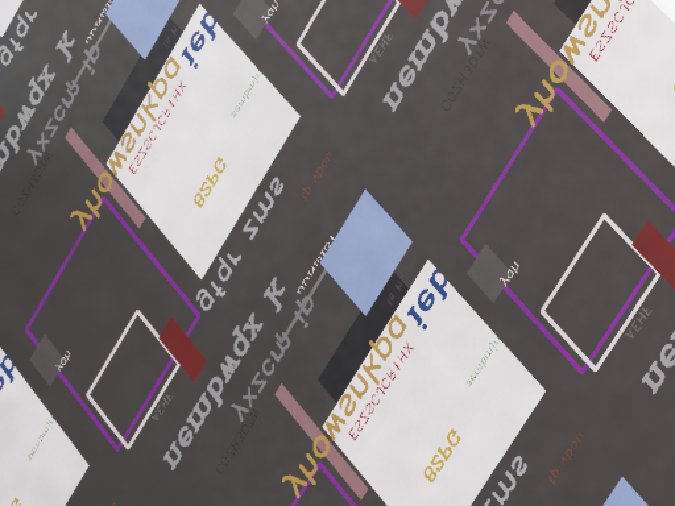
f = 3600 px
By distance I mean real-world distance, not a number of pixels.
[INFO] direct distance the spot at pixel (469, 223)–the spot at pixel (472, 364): 2.8 centimetres
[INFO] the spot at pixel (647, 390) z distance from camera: 66.9 centimetres
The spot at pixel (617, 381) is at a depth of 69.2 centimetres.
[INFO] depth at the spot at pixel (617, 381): 69.2 centimetres
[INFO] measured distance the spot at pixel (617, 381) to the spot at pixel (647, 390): 0.8 centimetres
